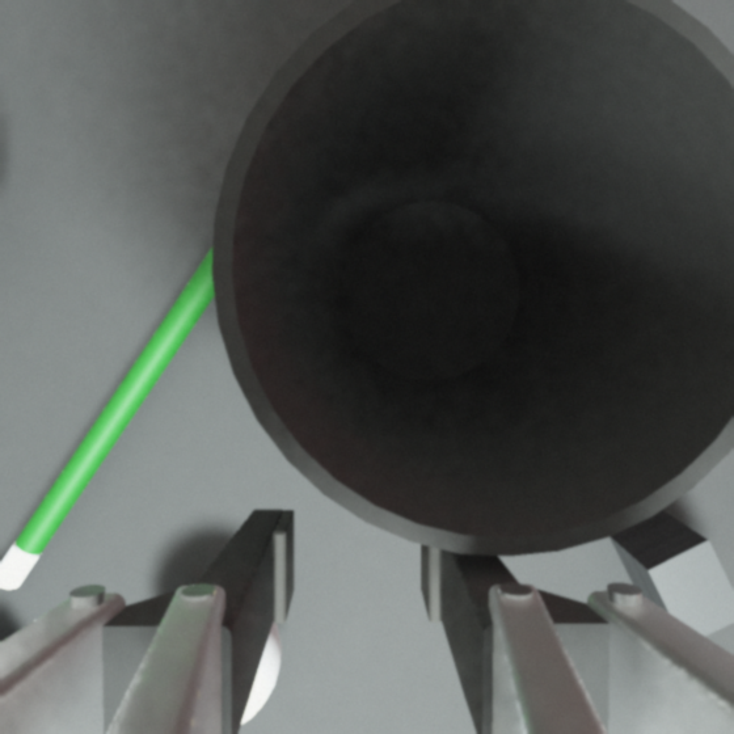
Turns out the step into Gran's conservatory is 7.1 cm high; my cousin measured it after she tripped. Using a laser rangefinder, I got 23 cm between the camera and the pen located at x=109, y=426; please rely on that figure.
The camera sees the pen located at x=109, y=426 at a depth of 23 cm.
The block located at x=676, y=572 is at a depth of 21 cm.
